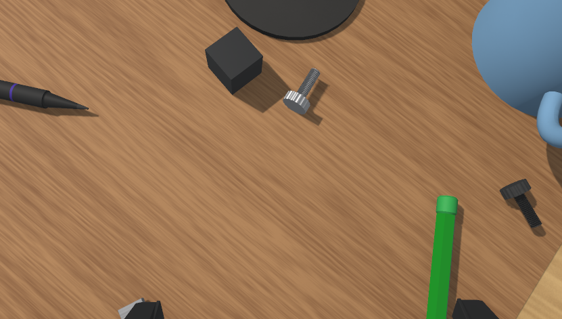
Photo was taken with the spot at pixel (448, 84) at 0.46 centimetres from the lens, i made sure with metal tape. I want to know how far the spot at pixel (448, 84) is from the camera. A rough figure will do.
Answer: I think there's been a mix-up: it looks like 25 centimetres, not 0.46 centimetres.
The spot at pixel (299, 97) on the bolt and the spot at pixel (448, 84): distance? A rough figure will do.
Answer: Around 9 centimetres, point to point.
